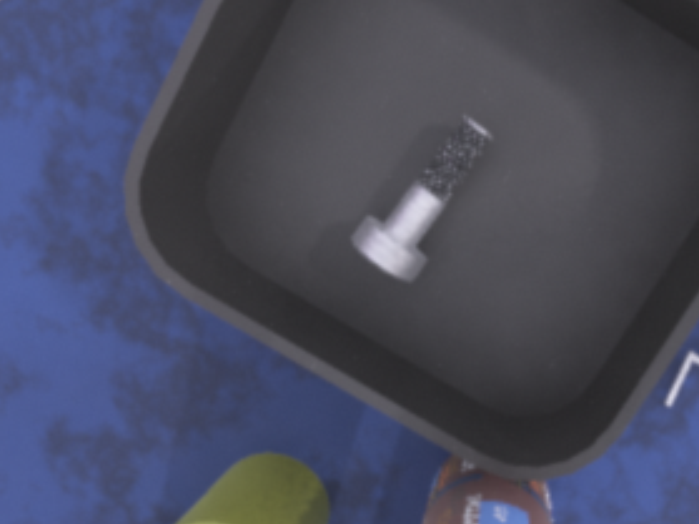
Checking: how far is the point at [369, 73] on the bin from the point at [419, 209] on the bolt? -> 6.3cm
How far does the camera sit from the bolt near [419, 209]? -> 32.7cm
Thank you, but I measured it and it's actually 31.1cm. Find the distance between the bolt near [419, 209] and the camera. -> 31.1cm
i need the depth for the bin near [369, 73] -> 33.2cm
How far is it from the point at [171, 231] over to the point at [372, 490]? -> 13.8cm
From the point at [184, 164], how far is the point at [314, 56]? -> 6.7cm
